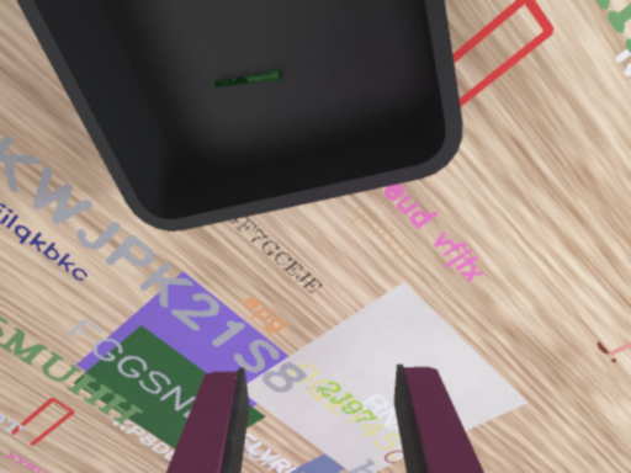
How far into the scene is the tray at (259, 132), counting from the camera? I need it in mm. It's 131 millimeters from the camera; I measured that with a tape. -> 131 millimeters
